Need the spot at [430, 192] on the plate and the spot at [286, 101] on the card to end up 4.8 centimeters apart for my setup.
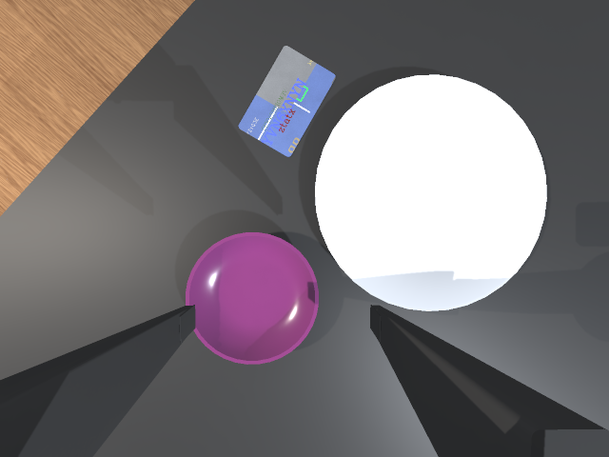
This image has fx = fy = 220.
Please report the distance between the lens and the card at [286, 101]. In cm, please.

19.4 centimeters

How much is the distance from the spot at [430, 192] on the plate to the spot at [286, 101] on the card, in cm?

15.4 centimeters

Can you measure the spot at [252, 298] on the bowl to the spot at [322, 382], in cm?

10.1 centimeters

